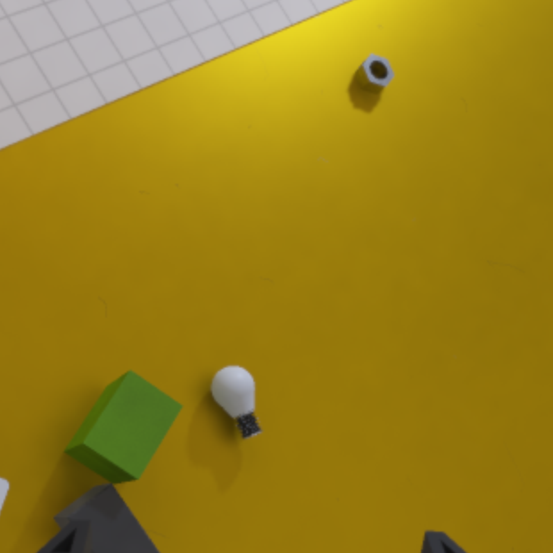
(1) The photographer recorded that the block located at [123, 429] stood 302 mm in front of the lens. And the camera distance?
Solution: 302 mm
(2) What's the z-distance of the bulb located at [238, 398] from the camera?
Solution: 352 mm
